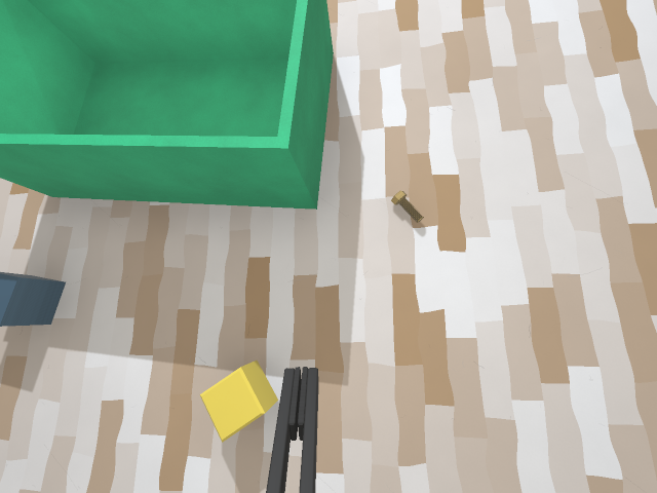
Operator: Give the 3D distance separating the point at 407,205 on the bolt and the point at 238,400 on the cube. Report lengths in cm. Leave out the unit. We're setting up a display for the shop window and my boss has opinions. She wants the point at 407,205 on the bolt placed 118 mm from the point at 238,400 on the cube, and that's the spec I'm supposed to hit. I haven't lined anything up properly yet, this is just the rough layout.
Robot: 15.3
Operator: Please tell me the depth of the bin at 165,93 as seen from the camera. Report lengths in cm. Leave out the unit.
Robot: 24.4
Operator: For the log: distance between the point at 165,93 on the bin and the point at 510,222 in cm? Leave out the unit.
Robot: 28.1
